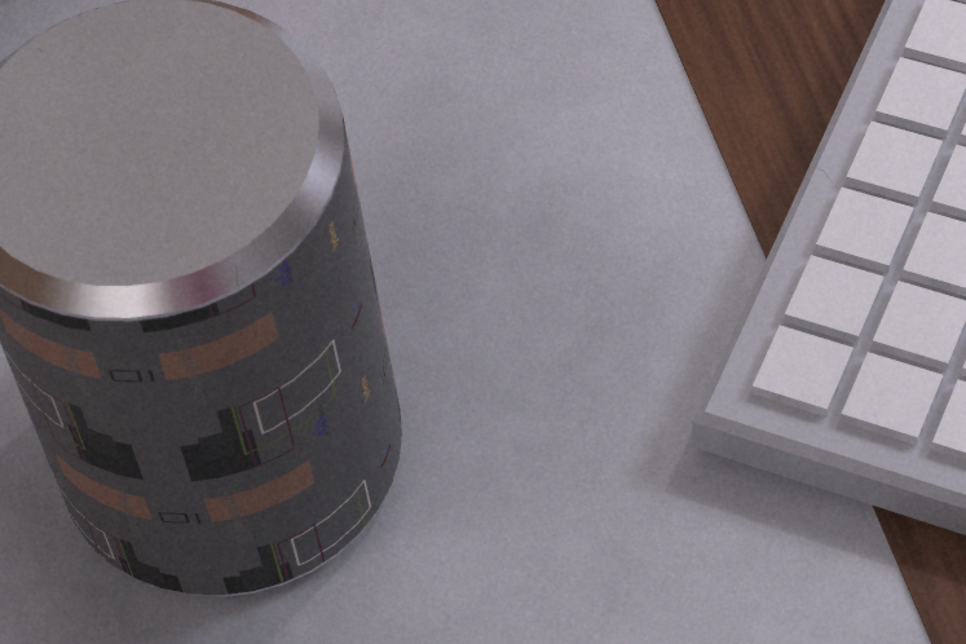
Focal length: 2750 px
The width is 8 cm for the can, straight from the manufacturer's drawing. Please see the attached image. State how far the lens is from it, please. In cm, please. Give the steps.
Actual size = 8.0 cm (as stated)
Edge pixels: (11, 367), (364, 226)
Size in pixels = sqrt((364 - 11)**2 + (367 - 226)**2) = 380 px
Depth = focal length * actual size / size in pixels = 2750 * 8.0 / 380 = 57.9 cm
